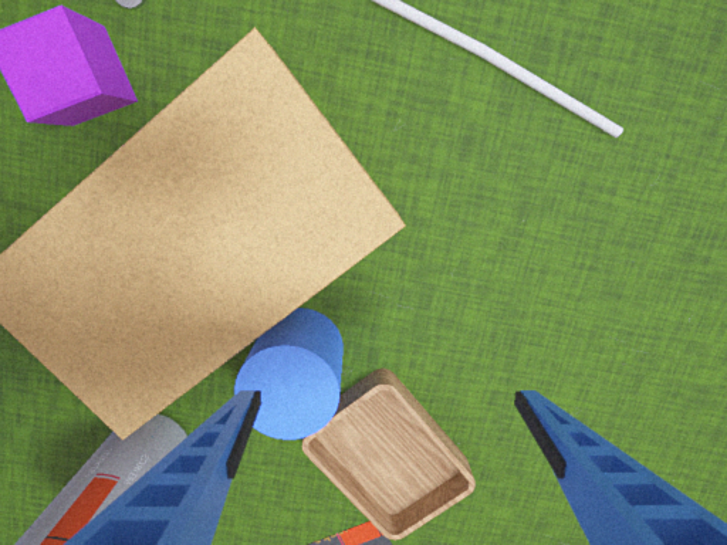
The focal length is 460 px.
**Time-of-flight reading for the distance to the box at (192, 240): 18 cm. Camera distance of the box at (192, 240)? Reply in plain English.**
The box at (192, 240) is at a depth of 18 cm.

